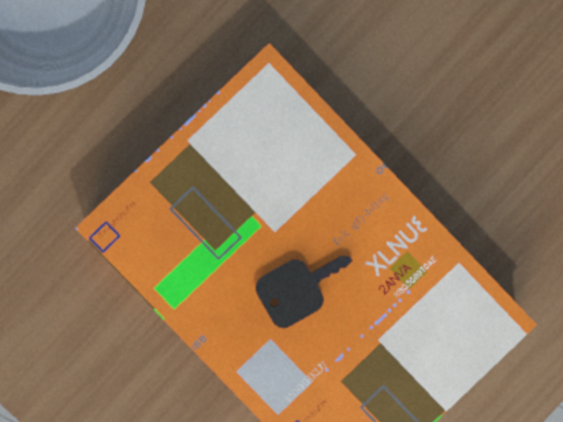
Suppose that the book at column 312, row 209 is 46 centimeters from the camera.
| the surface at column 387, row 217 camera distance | 46.1 centimeters |
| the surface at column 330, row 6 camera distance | 48.4 centimeters |
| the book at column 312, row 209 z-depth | 46 centimeters |
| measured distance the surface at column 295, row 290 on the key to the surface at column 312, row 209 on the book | 5 centimeters |
